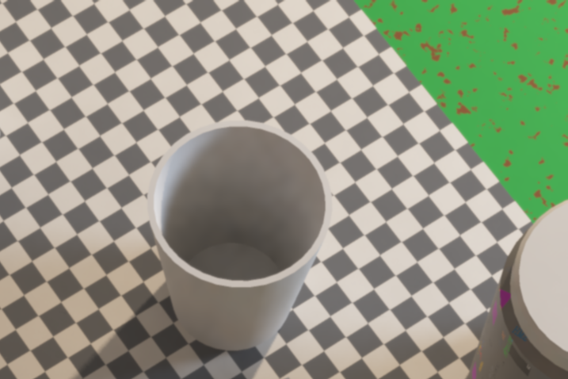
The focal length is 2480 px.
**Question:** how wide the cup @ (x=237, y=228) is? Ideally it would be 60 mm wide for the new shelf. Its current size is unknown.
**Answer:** It's about 79 mm across.

